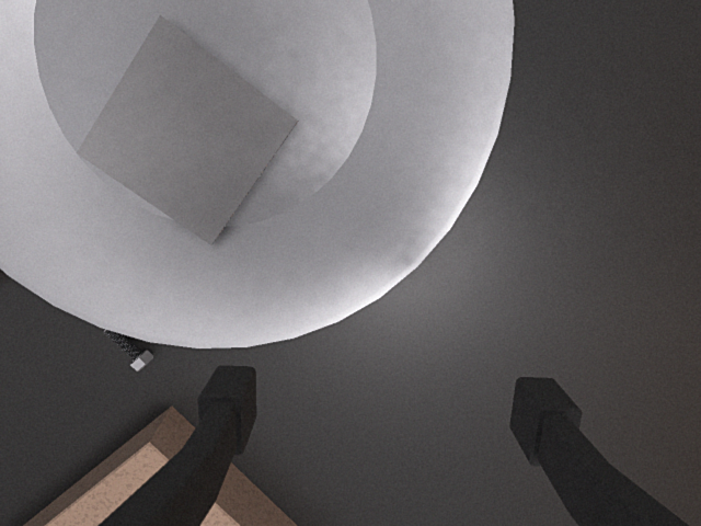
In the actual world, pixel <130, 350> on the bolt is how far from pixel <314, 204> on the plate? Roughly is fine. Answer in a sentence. Between pixel <130, 350> on the bolt and pixel <314, 204> on the plate, the distance is 11cm.
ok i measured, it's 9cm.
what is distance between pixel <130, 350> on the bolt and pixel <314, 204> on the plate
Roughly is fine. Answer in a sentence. Between pixel <130, 350> on the bolt and pixel <314, 204> on the plate, the distance is 9cm.
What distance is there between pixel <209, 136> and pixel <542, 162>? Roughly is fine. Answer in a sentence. Measured in 3D, the distance from pixel <209, 136> to pixel <542, 162> is 12cm.
